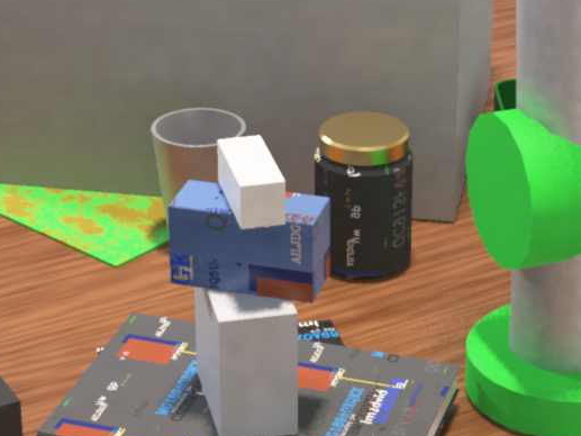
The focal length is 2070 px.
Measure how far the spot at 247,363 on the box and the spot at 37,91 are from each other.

Somewhere around 42.7 cm.

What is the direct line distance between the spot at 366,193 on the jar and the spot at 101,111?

Around 24 cm, point to point.

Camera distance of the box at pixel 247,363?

Somewhere near 119.8 cm.

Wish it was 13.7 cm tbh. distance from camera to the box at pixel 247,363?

The camera is 119.8 cm from the box at pixel 247,363.

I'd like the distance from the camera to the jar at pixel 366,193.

Depth: 141.9 cm.

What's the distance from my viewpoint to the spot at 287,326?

Depth: 119.2 cm.

